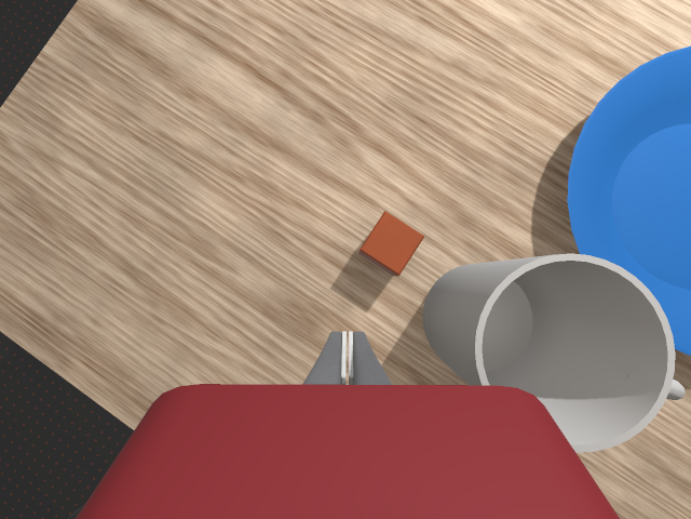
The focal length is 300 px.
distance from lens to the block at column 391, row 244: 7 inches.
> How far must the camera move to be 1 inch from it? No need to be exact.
6 inches
